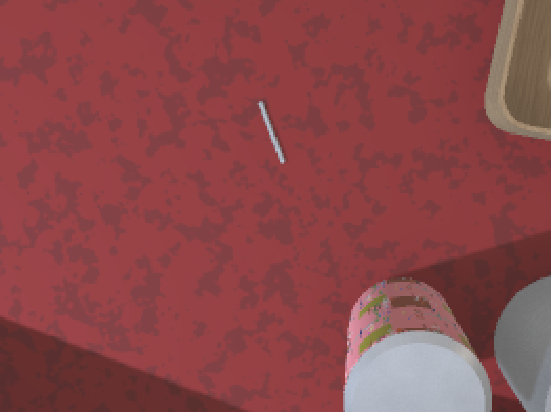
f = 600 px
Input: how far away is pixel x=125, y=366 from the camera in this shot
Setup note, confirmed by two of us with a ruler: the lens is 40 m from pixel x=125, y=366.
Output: I think there's been a mix-up: it looks like 39.8 cm, not 40 m.
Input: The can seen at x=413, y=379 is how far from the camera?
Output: Roughly 24.9 cm
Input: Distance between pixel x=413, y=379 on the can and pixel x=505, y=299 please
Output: Roughly 14 cm
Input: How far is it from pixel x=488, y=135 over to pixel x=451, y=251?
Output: Roughly 7.4 cm
